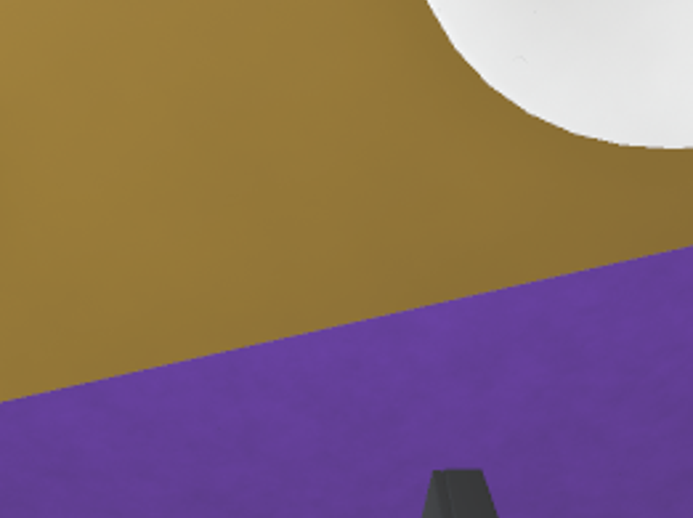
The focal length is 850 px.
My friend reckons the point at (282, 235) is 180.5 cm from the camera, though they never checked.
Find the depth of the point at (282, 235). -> About 32.3 cm
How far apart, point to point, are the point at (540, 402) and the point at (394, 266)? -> About 119.7 cm
